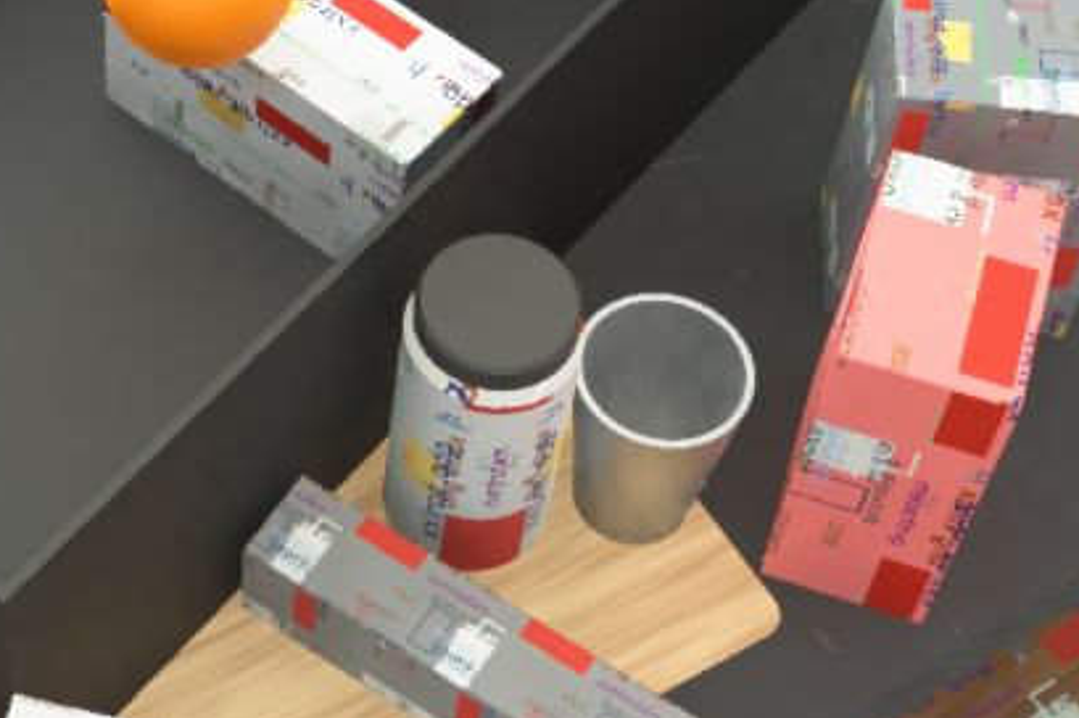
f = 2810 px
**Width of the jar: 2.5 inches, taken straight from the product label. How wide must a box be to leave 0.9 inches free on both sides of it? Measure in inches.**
4.3 inches

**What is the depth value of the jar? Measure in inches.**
40.4 inches

